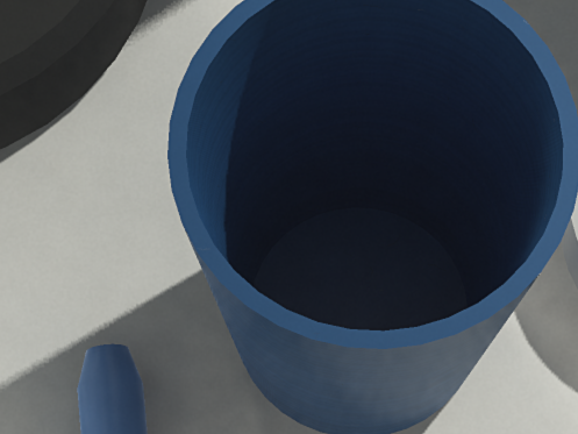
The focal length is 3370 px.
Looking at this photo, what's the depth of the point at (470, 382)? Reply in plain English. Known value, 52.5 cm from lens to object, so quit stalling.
52.5 cm.

